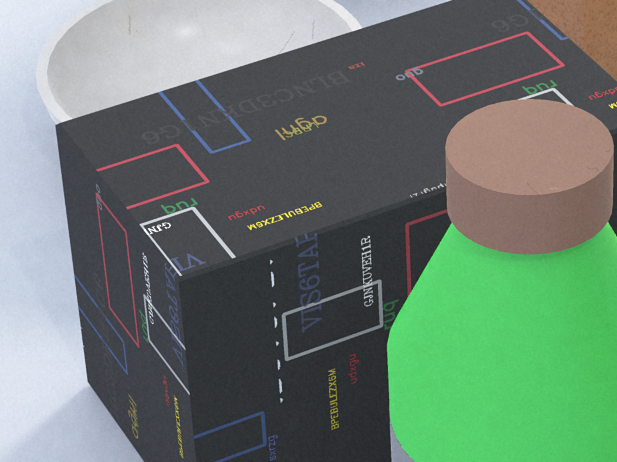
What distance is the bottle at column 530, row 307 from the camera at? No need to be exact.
0.5 m
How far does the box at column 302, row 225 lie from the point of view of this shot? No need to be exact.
0.61 m
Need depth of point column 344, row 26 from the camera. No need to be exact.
0.77 m
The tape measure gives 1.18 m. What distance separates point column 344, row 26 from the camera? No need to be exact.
1.18 m
